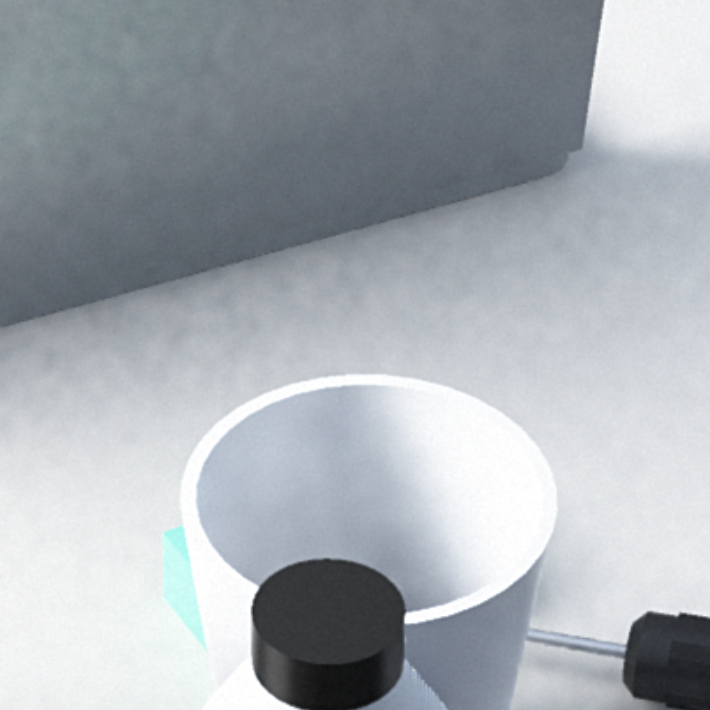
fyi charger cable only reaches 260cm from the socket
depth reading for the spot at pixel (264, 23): 119.2cm
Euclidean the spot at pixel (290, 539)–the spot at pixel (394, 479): 2.6cm
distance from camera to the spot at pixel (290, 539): 109.8cm
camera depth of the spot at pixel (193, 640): 115cm
